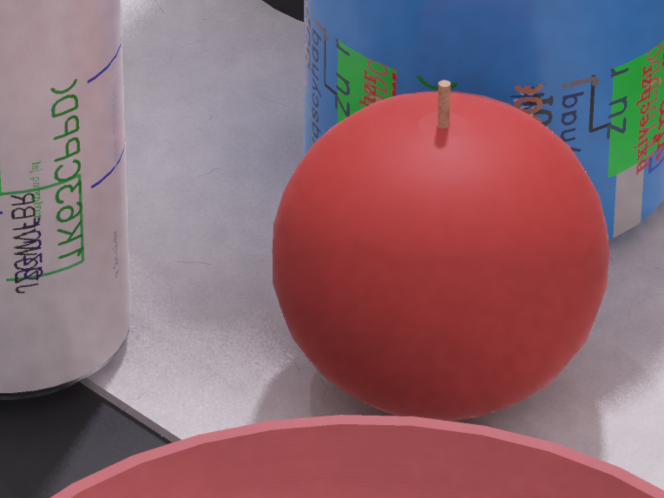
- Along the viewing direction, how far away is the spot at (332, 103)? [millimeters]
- Estimated at 842 mm.
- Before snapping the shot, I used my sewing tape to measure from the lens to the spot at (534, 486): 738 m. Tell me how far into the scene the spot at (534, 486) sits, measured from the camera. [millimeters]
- It looks closer to 738 mm, so I'd double-check that 738 m.
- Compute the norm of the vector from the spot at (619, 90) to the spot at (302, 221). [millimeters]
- 90 mm
